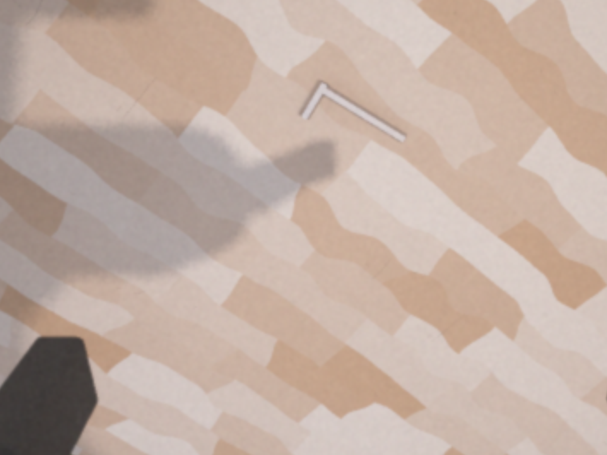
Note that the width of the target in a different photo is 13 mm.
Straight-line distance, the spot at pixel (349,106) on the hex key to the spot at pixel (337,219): 60 mm.
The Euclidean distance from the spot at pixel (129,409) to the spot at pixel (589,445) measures 282 mm.
